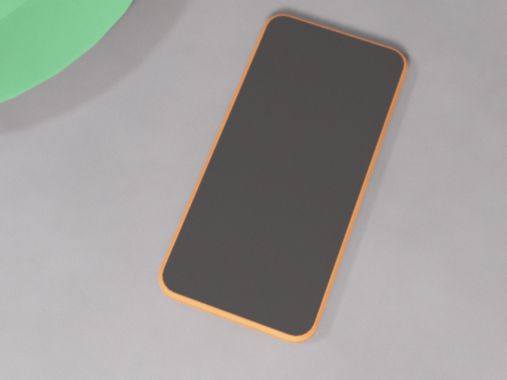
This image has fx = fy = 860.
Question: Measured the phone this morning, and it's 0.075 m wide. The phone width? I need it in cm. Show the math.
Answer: True size = 7.5 cm (from the question)
No estimate is needed, so the answer is 7.5 cm.
